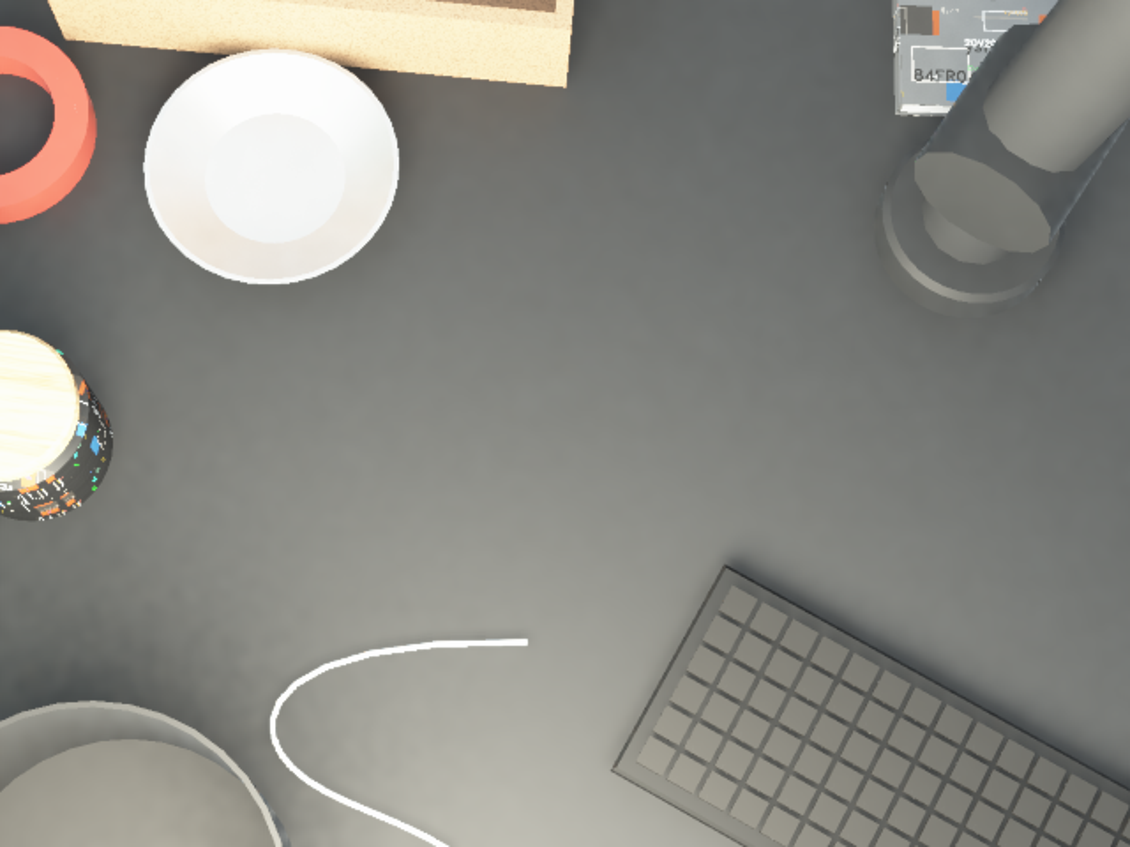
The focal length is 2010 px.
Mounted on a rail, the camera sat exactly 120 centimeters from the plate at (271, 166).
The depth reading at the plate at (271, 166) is 120 centimeters.
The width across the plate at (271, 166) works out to 15 centimeters.
